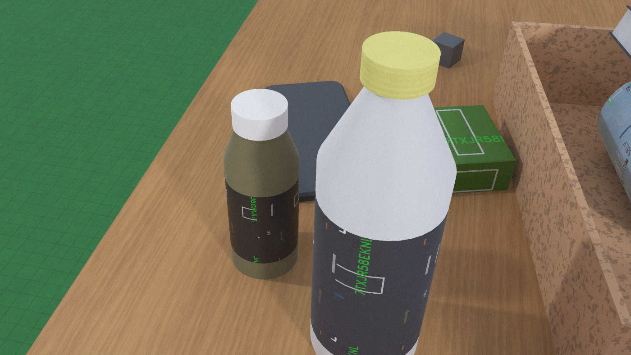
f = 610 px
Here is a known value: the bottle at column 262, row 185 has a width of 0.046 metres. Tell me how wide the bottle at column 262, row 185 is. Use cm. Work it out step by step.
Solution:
Real span ≈ 4.6 cm (given)
Answer: 4.6 cm
